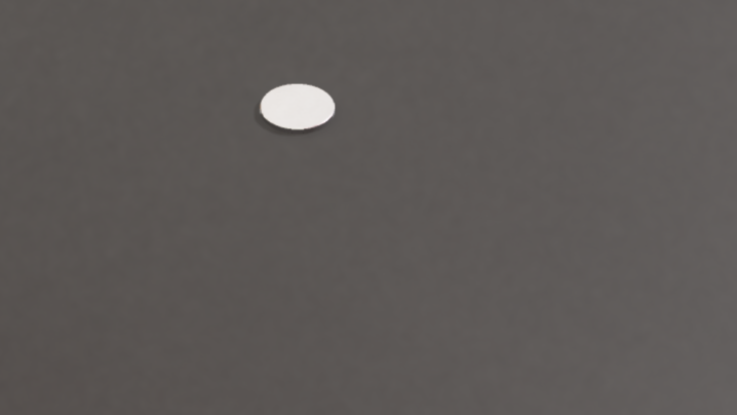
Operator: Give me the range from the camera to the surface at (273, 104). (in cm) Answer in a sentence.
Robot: Along the camera's viewing axis, the surface at (273, 104) is 58.7 centimeters out.
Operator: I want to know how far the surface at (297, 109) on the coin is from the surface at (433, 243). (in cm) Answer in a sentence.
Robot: Between the surface at (297, 109) on the coin and the surface at (433, 243), the distance is 6.6 centimeters.
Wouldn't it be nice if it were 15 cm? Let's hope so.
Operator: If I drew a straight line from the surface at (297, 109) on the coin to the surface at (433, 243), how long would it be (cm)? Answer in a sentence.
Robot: The segment joining the surface at (297, 109) on the coin and the surface at (433, 243) has a length of 6.6 centimeters.
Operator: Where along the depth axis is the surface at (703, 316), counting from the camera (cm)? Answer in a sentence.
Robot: The distance between the lens and the surface at (703, 316) is 52.7 centimeters.
